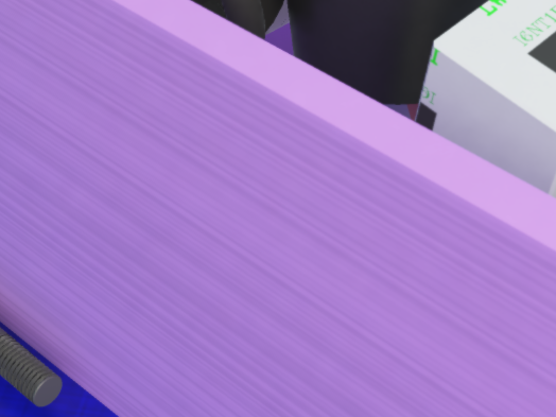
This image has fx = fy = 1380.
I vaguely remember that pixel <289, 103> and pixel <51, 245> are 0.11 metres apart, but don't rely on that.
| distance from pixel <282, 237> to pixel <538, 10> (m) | 0.08 |
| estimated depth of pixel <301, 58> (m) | 0.42 |
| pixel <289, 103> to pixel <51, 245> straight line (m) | 0.15 |
